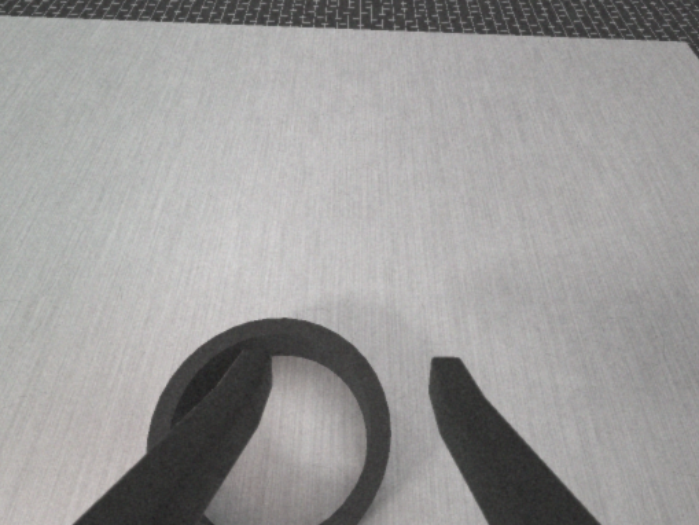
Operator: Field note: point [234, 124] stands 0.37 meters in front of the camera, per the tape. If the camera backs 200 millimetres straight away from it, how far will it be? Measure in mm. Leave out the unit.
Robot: 570
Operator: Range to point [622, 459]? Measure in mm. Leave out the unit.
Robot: 232
